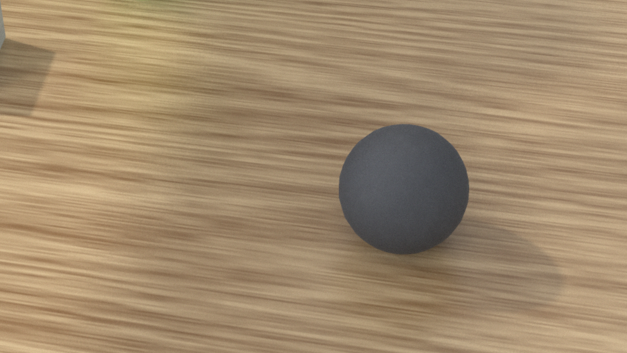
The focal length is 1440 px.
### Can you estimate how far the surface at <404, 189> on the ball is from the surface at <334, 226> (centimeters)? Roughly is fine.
6 cm.

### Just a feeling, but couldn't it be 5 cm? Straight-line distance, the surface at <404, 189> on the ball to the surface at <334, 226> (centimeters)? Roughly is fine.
6 cm.

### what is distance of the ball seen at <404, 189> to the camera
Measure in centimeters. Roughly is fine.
60 cm.

